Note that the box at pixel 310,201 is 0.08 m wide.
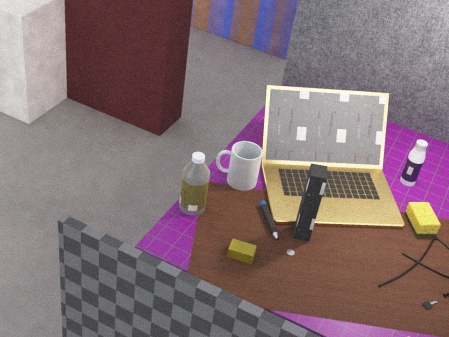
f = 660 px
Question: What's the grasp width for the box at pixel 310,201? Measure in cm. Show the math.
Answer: Real span = 8.0 cm (as stated)
Answer: 8.0 cm
